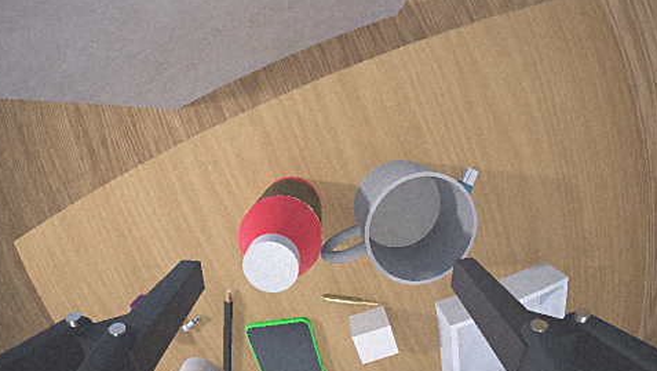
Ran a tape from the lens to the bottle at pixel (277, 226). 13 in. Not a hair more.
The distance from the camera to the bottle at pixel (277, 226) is 13 in.
